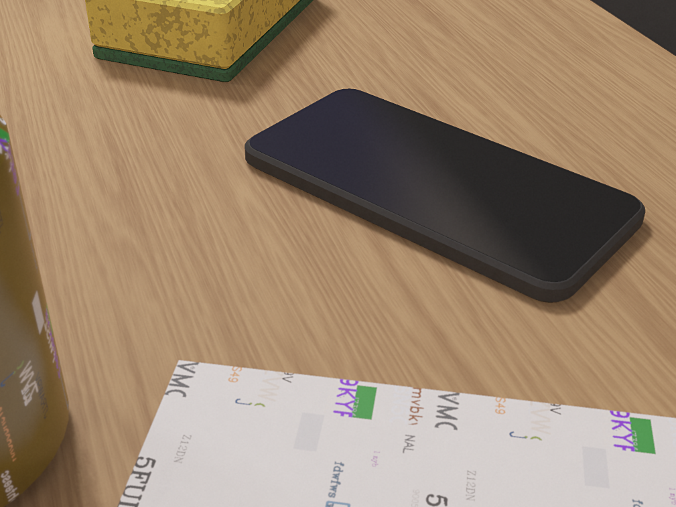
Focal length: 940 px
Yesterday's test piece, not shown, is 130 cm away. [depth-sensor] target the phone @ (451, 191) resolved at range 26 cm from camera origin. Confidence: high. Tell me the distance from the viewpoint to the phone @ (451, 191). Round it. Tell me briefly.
26 cm.
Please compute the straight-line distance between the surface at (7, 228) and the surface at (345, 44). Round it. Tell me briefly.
22 cm
